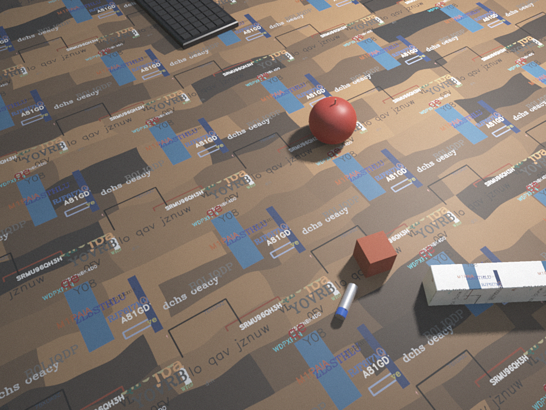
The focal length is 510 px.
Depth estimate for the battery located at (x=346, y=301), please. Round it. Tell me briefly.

It's 0.67 metres away.

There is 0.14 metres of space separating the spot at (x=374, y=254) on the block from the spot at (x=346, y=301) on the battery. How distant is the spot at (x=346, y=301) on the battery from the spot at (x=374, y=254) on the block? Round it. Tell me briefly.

Straight line: 0.14 metres.

